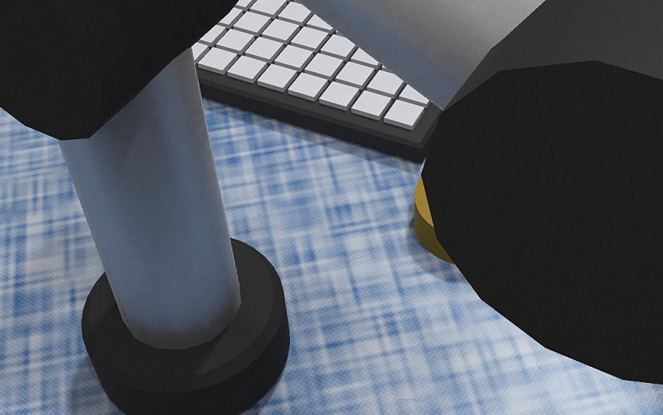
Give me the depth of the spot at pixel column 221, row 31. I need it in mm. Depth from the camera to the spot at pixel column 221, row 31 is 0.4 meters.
400 millimeters
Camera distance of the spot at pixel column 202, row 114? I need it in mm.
~230 millimeters
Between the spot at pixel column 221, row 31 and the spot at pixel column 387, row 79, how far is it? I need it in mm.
~77 millimeters
